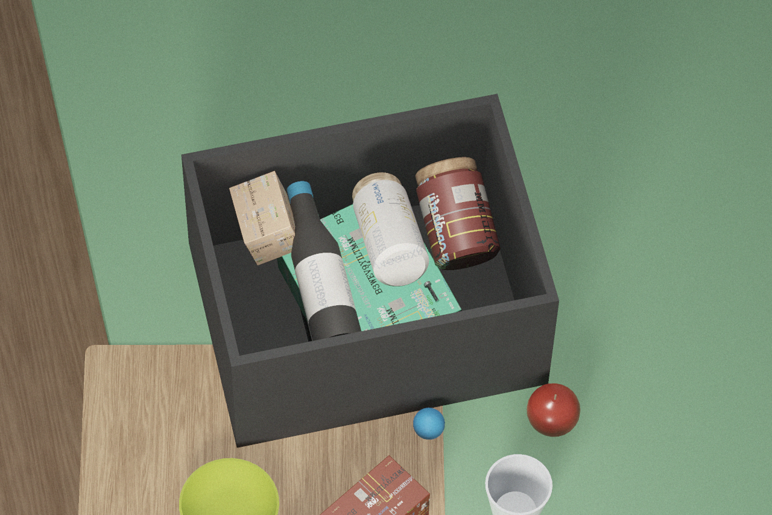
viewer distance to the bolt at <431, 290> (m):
3.8
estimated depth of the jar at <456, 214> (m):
3.8
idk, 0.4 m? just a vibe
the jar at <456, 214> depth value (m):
3.8
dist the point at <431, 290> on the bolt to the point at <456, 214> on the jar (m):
0.1
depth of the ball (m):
3.8
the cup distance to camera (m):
3.8
